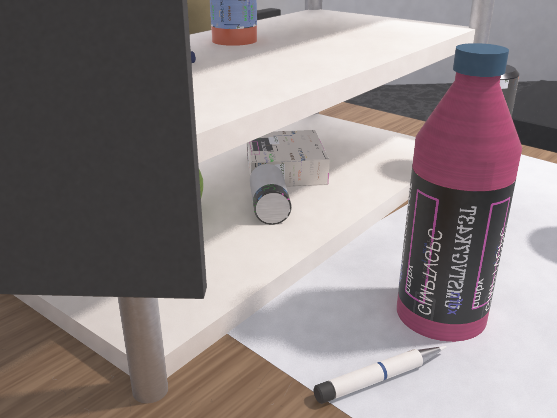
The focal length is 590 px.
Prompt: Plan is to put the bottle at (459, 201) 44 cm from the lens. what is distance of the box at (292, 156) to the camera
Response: 58.5 cm from the camera.

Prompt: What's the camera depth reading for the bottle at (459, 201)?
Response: 35.8 cm or so.

